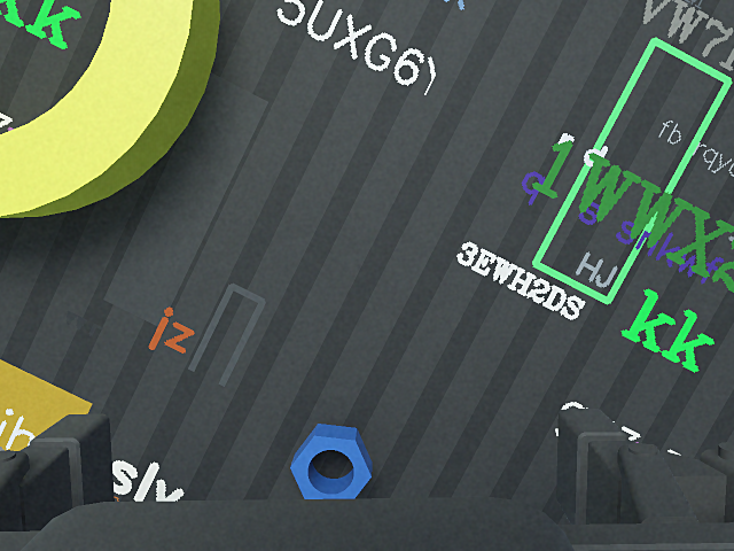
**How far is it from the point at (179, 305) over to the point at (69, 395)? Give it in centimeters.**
4.1

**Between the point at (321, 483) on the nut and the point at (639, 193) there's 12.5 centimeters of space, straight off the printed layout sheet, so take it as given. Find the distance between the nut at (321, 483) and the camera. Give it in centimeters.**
19.4

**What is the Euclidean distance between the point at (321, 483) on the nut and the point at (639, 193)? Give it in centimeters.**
12.5

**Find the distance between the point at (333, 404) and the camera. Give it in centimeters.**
19.7

